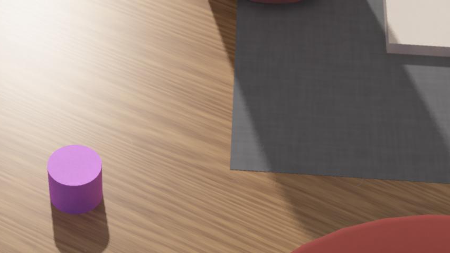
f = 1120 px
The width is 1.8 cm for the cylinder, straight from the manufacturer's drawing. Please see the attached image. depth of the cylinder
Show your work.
True size ≈ 1.8 cm (your figure)
Edge pixels: (48, 180), (102, 178)
Size in the image = √((102 - 48)² + (180 - 178)²) = 54 px
Distance from the camera = focal length · true size / size in the image = 1120 · 1.8 / 54 = 37.3 cm
